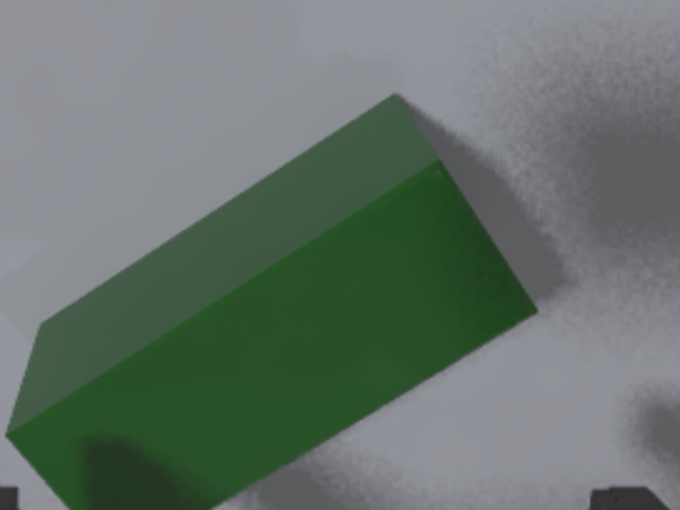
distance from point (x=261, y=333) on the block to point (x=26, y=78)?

55 mm

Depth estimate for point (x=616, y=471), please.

203 mm

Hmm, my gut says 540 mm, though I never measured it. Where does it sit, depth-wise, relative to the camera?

203 mm

